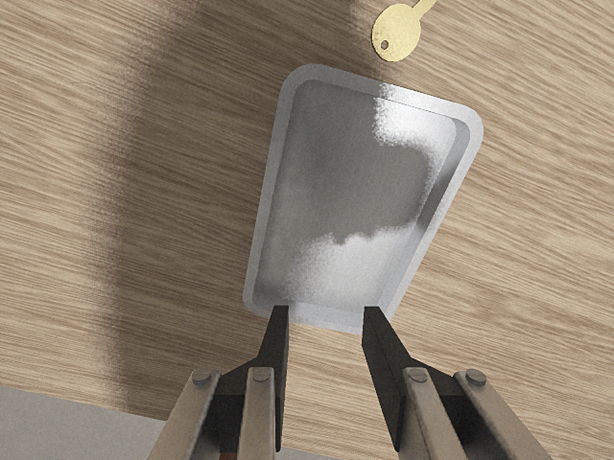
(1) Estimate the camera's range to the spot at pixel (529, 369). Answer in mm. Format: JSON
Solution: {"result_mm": 254}
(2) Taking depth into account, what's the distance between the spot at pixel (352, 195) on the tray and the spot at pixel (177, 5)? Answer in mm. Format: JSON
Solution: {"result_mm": 132}
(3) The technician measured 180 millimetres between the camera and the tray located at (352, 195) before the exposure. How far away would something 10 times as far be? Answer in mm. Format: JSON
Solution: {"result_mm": 1800}
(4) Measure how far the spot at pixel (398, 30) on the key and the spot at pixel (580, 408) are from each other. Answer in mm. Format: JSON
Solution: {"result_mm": 391}
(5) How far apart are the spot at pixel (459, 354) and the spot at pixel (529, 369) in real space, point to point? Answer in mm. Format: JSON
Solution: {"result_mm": 72}
